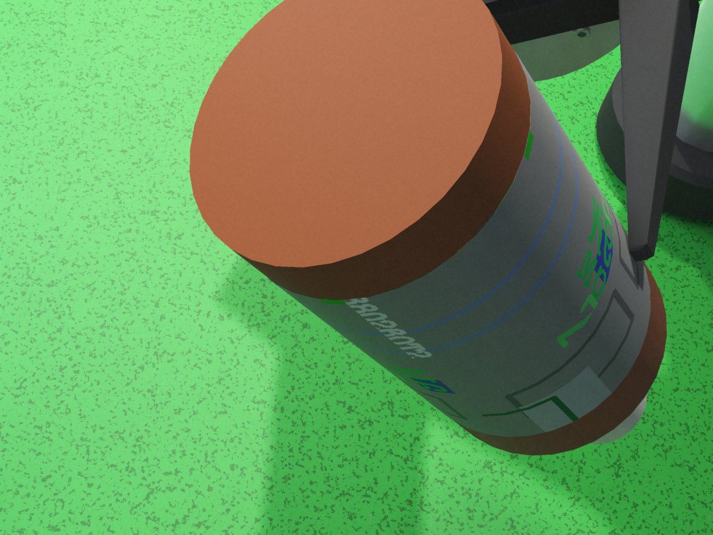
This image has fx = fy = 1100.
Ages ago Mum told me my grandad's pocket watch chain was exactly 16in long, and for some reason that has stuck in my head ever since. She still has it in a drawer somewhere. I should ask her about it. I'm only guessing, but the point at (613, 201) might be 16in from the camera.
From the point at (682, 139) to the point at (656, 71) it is 13in.
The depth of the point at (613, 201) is 24in.
